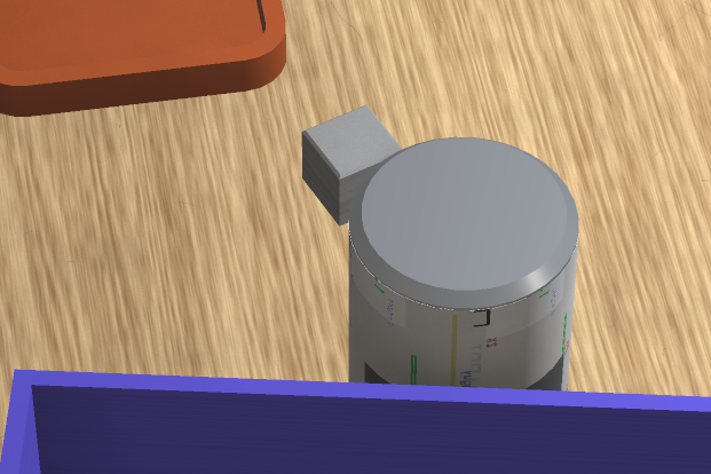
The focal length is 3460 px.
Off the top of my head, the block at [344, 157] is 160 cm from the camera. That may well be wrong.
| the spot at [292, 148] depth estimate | 128 cm |
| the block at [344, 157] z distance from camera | 124 cm |
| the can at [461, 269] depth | 109 cm |
